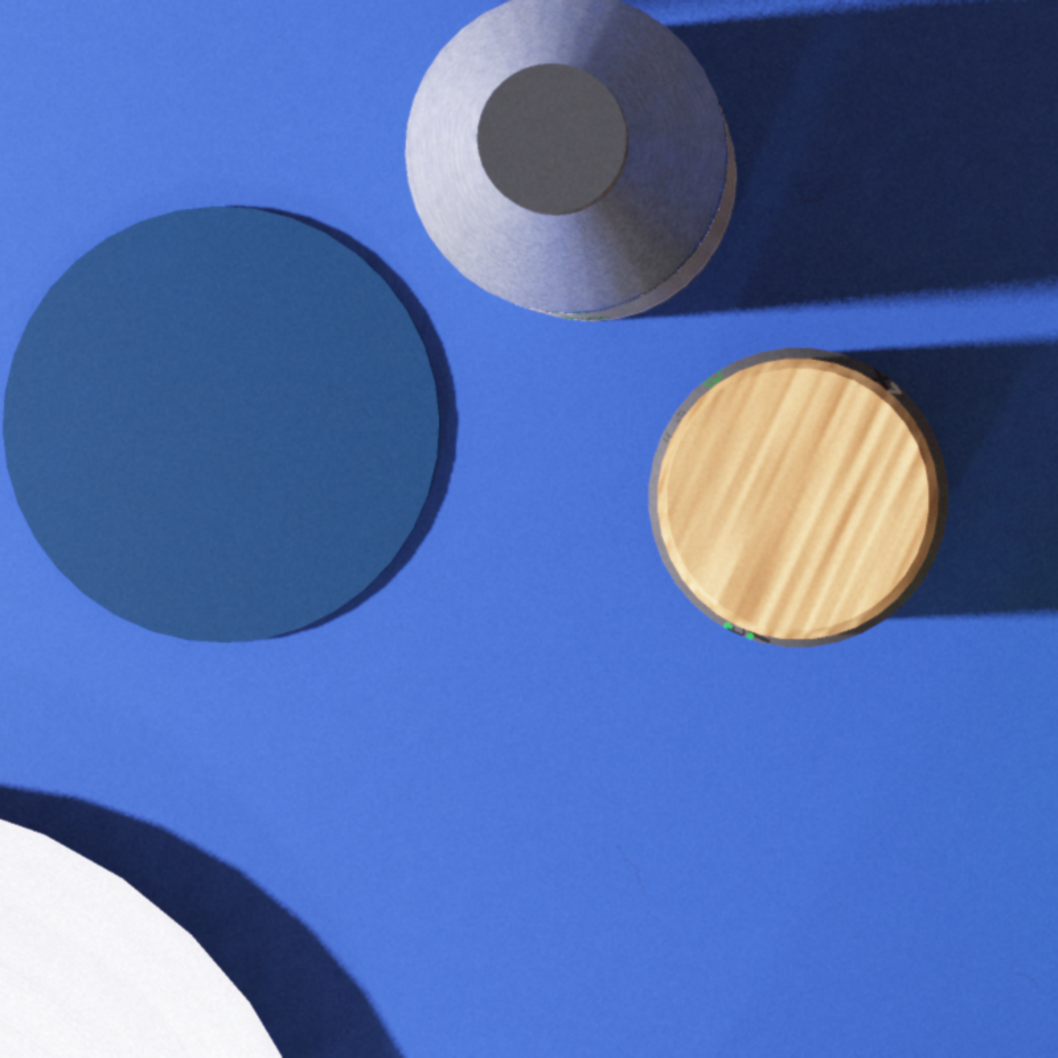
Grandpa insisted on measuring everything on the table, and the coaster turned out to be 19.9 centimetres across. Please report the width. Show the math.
Physical size = 19.9 cm (as stated)
So the width is 19.9 cm.
